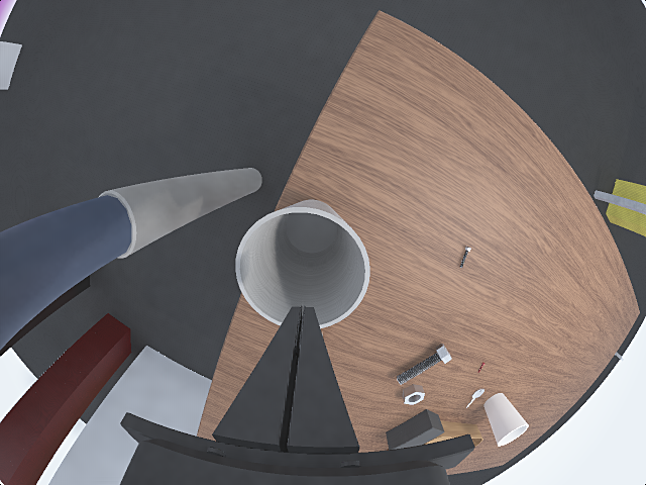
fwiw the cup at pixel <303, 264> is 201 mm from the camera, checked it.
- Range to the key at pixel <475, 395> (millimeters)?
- The depth is 295 mm.
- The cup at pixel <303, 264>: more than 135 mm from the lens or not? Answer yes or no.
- Yes
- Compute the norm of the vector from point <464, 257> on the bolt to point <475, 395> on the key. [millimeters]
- Straight line: 262 mm.
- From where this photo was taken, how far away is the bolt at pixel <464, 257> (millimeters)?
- Depth: 220 mm.
